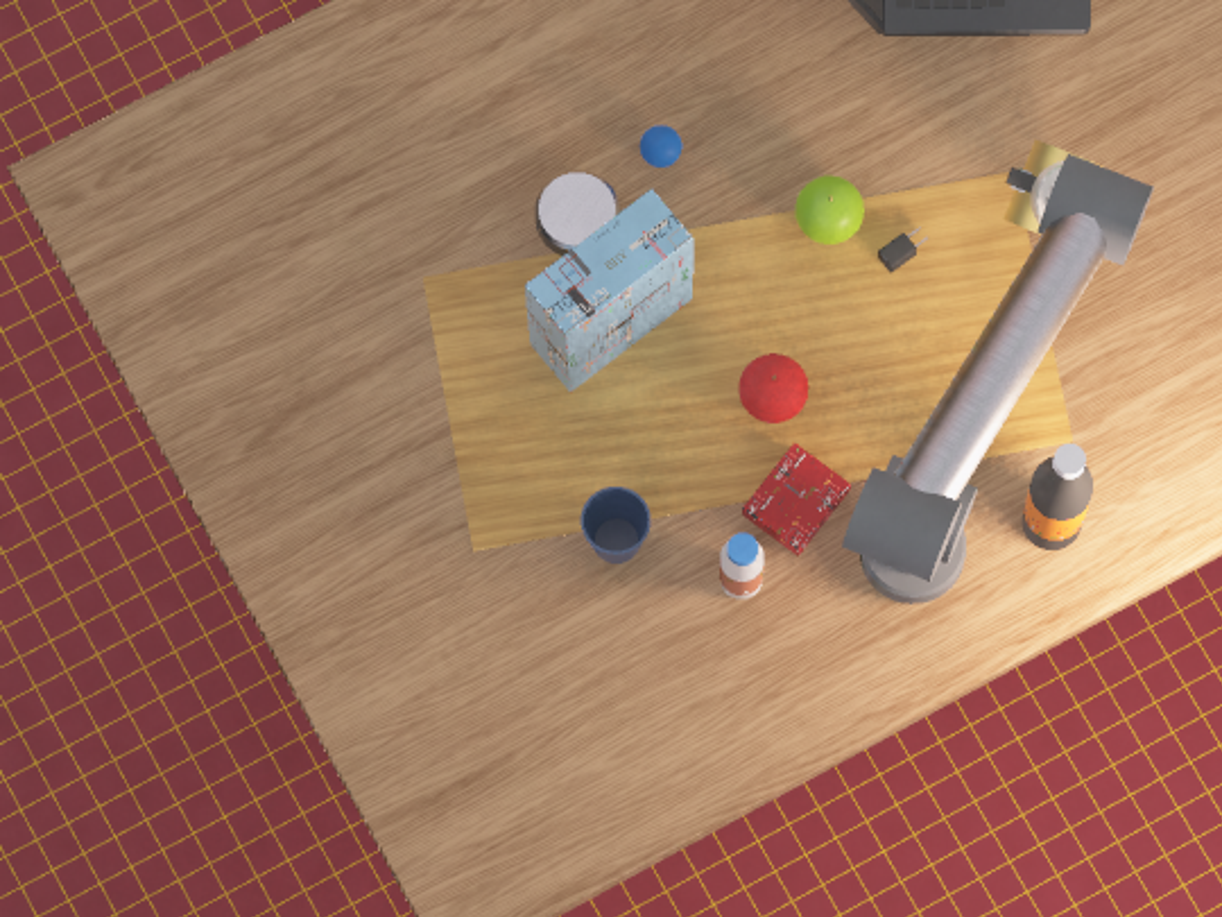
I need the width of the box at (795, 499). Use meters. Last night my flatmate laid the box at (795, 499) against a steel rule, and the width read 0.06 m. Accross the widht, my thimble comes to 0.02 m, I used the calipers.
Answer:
0.06
